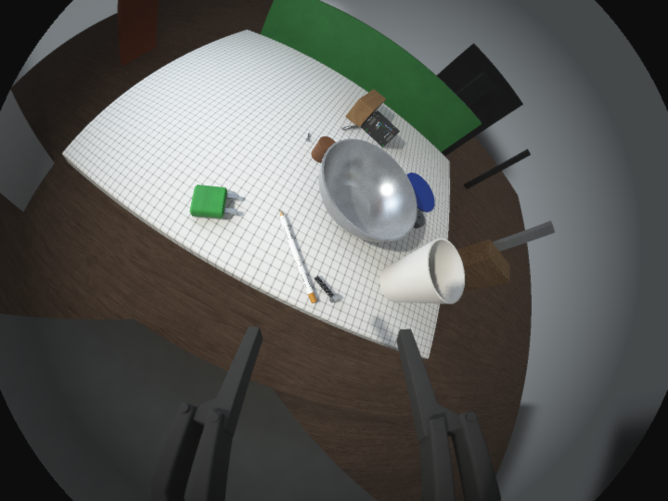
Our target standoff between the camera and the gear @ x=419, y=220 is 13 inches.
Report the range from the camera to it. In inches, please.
16.7
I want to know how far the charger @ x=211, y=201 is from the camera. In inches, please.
9.8
